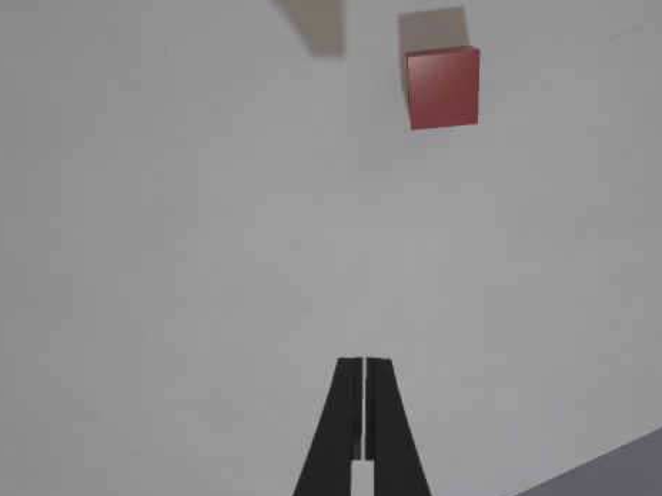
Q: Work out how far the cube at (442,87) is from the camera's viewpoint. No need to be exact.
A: Approx. 19 centimeters
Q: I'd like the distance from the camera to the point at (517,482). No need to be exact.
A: Approx. 33 centimeters
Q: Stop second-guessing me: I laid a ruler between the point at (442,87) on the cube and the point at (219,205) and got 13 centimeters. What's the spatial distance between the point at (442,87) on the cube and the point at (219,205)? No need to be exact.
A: 13 centimeters
